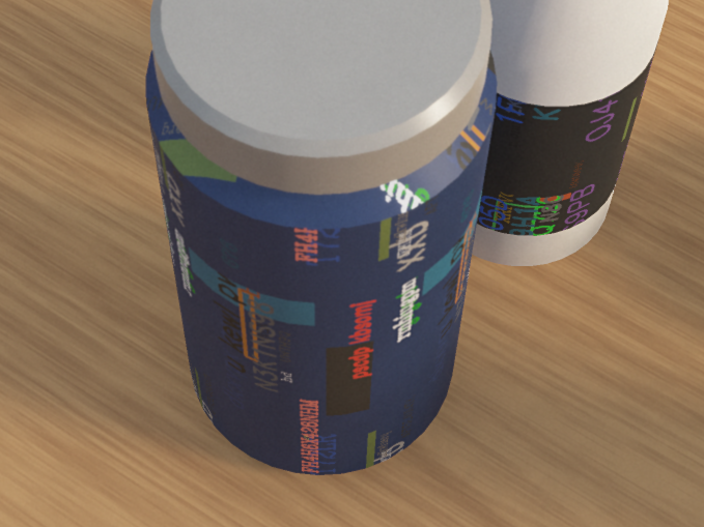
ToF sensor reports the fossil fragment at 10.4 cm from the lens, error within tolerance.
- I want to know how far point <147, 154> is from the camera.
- The camera is 41.3 cm from point <147, 154>.
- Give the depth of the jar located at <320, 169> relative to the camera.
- I'd say 25.6 cm.
